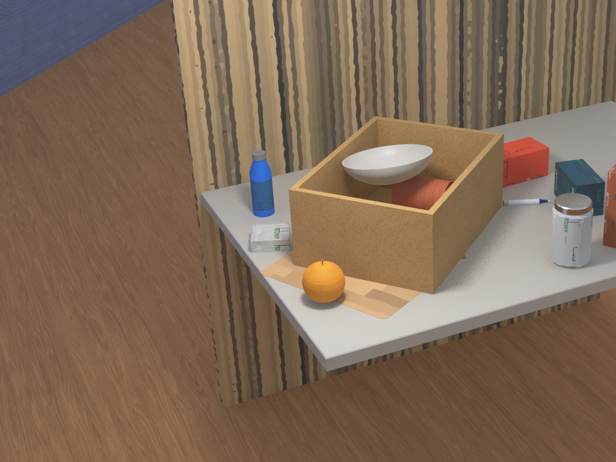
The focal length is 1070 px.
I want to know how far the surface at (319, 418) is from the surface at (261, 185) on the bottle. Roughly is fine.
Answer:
0.7 m.
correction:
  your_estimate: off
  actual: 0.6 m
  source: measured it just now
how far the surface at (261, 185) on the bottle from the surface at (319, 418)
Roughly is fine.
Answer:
0.6 m.
